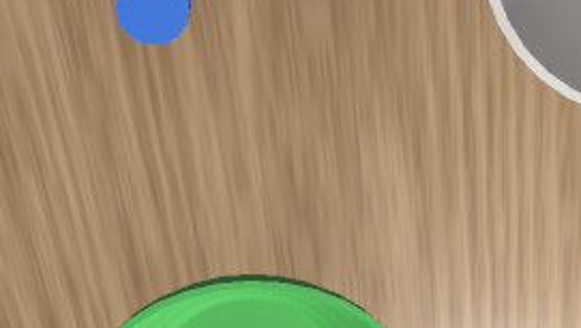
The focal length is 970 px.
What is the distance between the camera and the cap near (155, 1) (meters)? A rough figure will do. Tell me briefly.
The distance between the lens and the cap near (155, 1) is 0.3 m.

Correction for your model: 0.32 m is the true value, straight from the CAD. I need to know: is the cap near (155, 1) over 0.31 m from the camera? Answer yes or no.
yes

